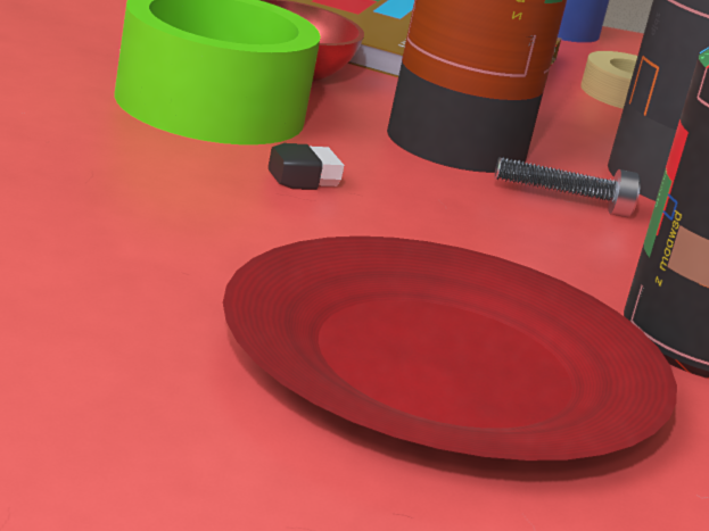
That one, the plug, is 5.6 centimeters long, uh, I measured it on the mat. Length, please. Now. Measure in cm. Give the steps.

Actual size = 5.6 cm (your figure)
No estimate is needed, so the answer is 5.6 cm.
